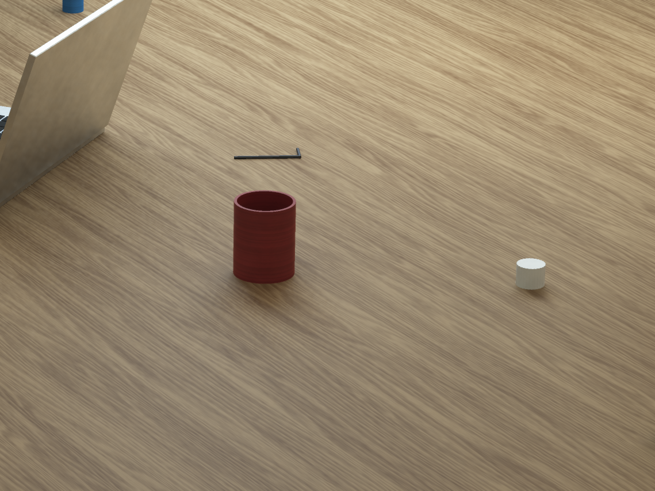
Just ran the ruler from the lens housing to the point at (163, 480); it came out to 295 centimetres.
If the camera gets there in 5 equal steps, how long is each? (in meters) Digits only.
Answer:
0.59
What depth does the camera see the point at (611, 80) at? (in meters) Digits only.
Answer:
4.05
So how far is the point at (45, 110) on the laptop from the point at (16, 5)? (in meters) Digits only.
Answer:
0.74
